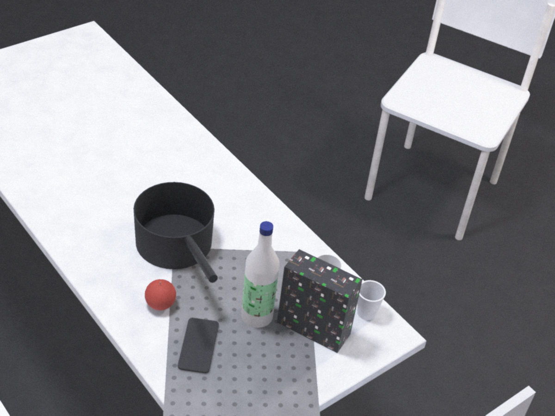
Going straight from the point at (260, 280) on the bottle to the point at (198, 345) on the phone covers 0.2 m.
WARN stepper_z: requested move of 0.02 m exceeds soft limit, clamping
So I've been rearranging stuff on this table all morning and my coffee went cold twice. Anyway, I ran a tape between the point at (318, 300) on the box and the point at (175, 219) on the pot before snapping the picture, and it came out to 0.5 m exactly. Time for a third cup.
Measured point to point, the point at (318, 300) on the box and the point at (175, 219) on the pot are 0.5 m apart.
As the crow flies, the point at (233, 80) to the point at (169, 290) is 2 m.
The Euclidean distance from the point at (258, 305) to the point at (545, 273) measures 1.5 m.
